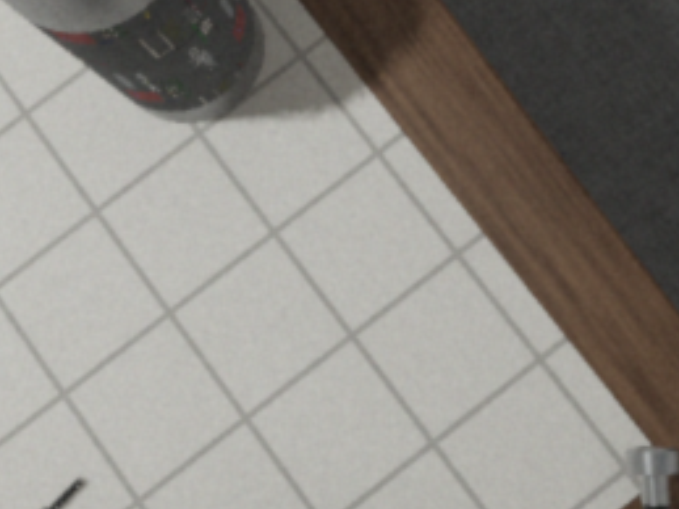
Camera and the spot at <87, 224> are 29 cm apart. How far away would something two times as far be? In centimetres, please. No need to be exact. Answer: 58 cm
